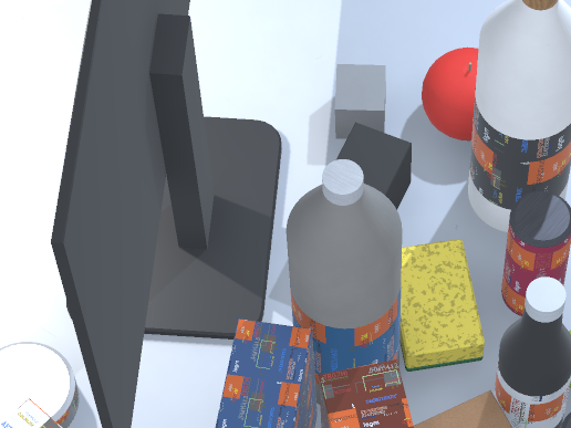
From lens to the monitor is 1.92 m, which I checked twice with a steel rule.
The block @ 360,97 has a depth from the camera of 2.36 m.
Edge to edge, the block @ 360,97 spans 0.05 m.
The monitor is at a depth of 1.92 m.
